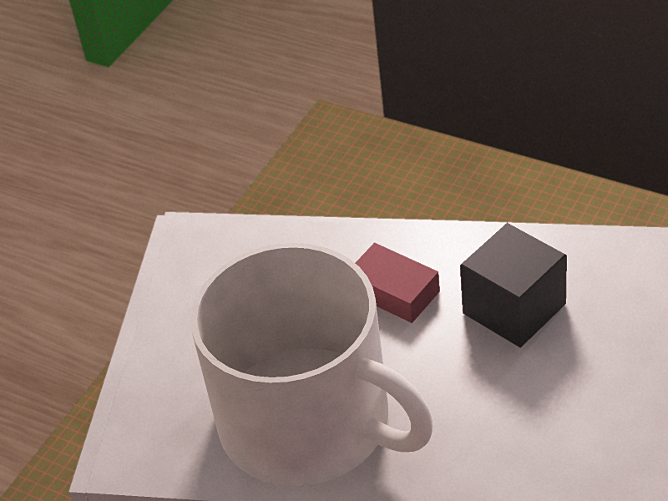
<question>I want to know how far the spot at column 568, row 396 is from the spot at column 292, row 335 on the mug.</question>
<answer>approximately 0.143 m</answer>
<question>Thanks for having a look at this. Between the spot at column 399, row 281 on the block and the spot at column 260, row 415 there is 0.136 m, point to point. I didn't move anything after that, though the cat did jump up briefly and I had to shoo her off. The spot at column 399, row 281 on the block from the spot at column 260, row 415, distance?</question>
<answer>0.136 m</answer>
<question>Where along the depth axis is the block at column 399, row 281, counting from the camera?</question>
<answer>approximately 0.782 m</answer>
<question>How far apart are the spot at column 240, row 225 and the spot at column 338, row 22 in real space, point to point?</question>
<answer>approximately 2.357 m</answer>
